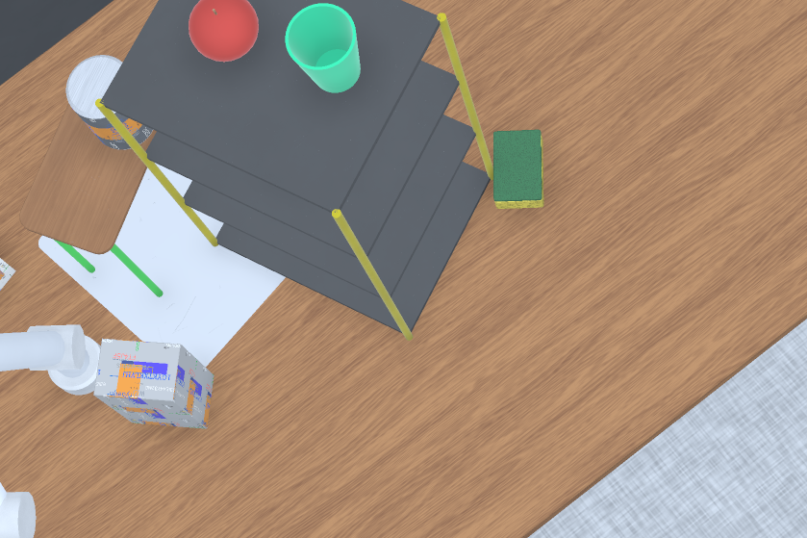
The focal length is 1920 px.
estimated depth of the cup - 1.9 m
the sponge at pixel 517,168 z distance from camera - 2.3 m
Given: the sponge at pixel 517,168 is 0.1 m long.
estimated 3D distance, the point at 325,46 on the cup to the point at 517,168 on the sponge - 0.5 m
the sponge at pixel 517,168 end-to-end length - 0.1 m
